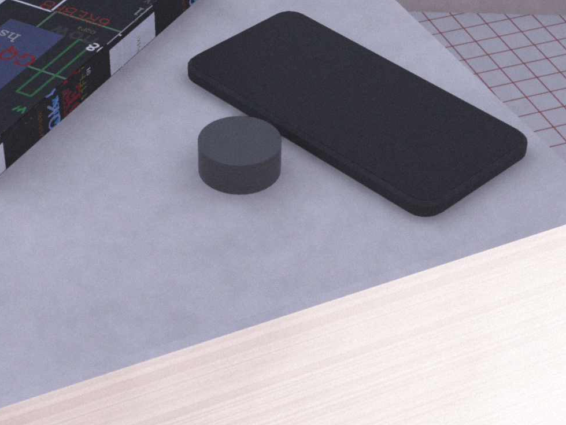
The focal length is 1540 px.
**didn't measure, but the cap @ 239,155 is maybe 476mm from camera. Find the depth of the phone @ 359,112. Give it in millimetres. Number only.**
666

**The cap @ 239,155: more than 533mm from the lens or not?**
Yes

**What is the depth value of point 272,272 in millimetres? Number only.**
596

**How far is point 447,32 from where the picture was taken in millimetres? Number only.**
3322

